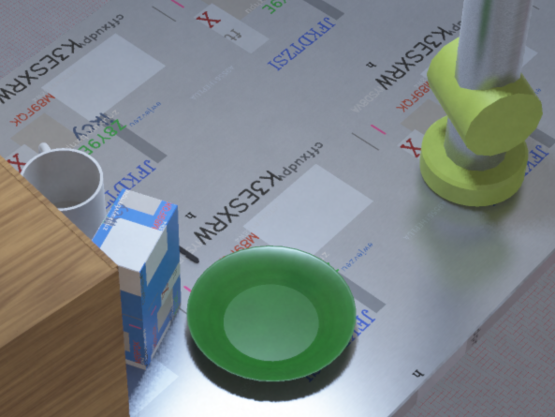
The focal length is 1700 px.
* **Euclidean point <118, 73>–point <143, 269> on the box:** 0.45 meters.
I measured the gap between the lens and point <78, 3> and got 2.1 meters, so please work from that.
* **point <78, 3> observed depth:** 2.1 meters.
